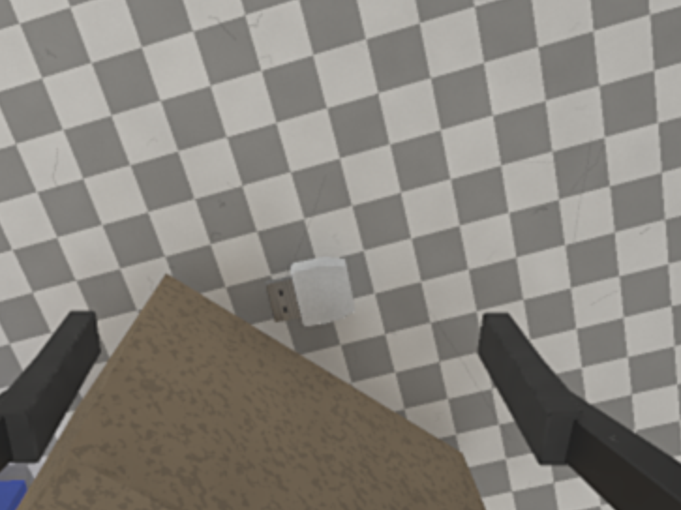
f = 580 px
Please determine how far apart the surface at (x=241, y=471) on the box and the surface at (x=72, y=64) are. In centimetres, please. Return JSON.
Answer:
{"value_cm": 12.3}
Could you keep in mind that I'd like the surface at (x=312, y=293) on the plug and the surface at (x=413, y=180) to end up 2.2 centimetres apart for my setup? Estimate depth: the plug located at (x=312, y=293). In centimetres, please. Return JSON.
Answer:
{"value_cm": 18.4}
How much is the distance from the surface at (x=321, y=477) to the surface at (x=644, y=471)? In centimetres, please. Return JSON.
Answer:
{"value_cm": 7.8}
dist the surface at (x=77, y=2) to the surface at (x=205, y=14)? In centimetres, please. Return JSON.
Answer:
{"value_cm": 3.6}
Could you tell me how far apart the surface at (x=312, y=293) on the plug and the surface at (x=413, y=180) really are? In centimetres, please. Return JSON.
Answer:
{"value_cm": 4.7}
